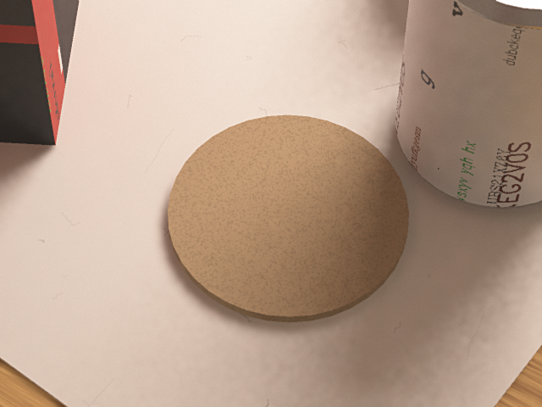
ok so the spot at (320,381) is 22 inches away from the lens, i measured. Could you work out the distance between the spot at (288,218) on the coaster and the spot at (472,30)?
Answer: ~4 inches.
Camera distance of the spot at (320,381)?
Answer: 22 inches.
